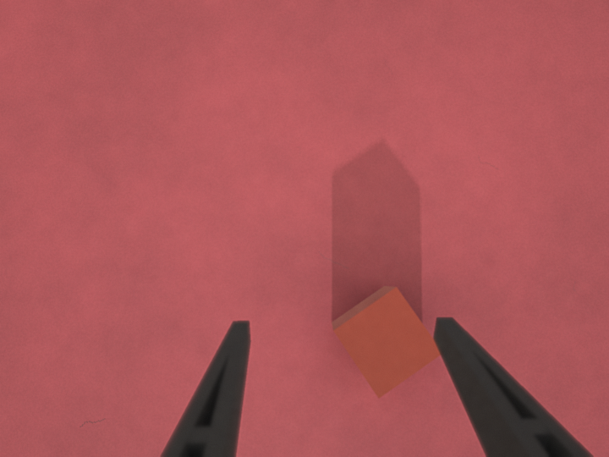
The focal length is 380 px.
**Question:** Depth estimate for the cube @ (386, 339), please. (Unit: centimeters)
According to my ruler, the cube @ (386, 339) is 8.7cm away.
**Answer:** 8.7

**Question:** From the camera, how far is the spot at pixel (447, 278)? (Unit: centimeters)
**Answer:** 10.6

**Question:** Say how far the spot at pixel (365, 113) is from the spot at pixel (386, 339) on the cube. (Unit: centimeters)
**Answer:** 6.6

